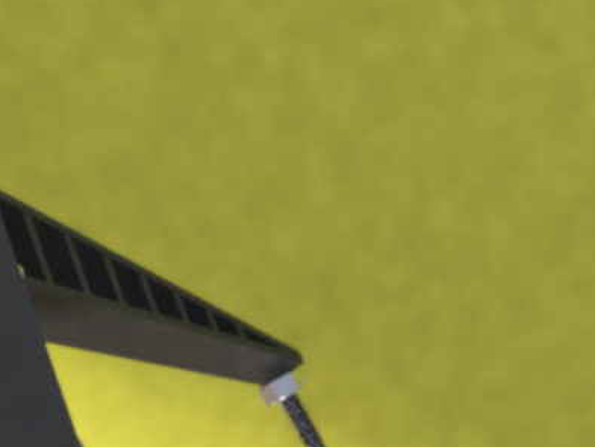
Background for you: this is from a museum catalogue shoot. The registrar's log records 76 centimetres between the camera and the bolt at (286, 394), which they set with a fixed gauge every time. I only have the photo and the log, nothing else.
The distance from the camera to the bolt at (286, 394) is 76 centimetres.
